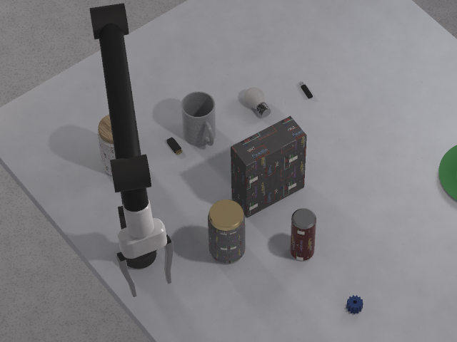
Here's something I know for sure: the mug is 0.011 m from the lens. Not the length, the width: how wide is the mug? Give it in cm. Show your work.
0.011 m can't be right, so I'll go by the picture.
Depth ≈ 329.4 cm
Edge pixels: (182, 119), (215, 118)
Size in the image = √((215 − 182)² + (119 − 118)²) = 33 px
Focal length ≈ 1440 px
Actual size = depth × size in the image / focal length = 329.4 × 33 / 1440 = 7.5 cm
